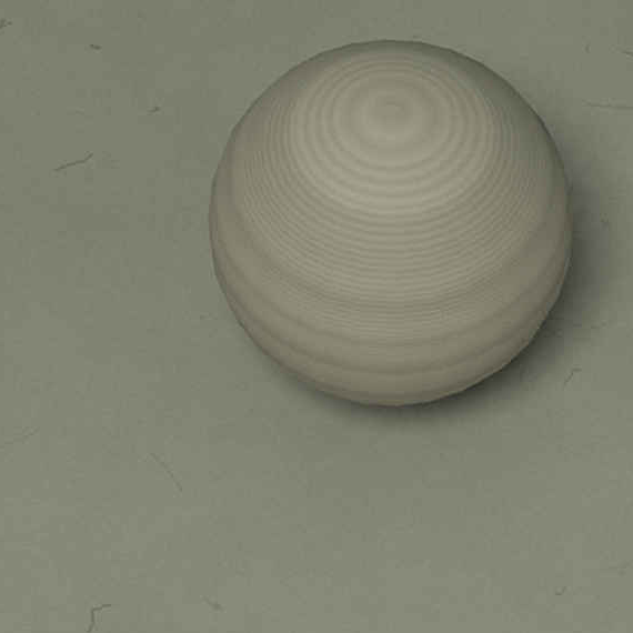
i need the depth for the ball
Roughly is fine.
about 30 centimetres
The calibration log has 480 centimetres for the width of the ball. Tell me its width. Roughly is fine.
Roughly 4 centimetres. The 480 centimetres figure must have the wrong number or unit.
